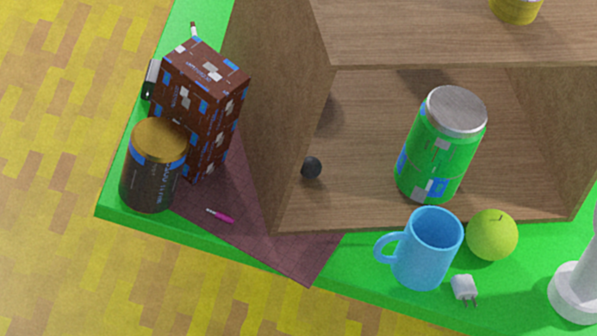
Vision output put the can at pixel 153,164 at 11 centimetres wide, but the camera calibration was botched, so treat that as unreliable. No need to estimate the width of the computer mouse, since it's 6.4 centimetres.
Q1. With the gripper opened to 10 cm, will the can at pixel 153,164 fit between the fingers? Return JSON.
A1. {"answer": true}

